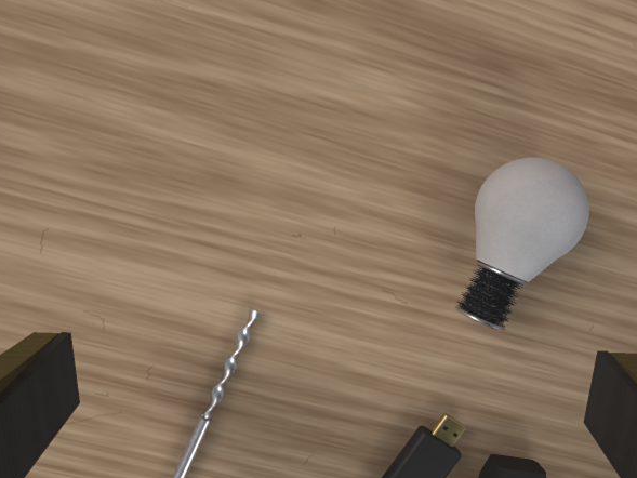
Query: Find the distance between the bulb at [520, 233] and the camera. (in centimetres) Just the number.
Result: 13.3
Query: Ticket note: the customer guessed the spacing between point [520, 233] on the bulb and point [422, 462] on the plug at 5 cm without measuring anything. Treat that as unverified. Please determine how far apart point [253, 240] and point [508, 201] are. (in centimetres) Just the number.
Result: 6.5
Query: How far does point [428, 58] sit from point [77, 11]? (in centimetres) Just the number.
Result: 8.9
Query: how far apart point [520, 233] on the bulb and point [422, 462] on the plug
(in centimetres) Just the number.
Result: 7.2
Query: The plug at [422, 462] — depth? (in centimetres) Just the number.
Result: 16
